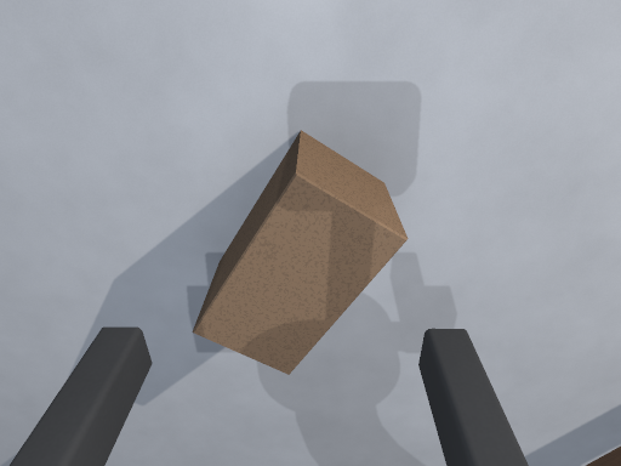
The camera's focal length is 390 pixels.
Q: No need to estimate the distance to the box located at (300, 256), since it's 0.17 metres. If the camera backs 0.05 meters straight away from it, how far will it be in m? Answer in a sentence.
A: That comes to 0.22 meters.
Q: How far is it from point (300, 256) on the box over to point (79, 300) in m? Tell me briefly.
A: Straight line: 0.186 meters.
